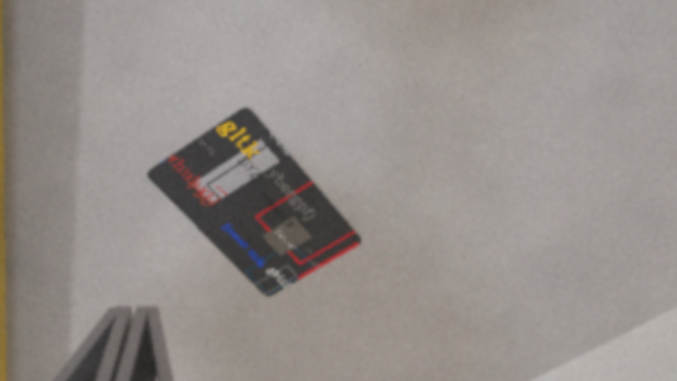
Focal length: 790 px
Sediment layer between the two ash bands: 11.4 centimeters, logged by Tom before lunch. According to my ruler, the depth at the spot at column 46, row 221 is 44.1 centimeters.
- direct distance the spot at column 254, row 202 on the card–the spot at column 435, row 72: 12.5 centimeters
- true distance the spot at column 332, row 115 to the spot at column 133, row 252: 14.5 centimeters
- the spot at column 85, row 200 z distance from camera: 43.5 centimeters
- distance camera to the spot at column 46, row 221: 44.1 centimeters
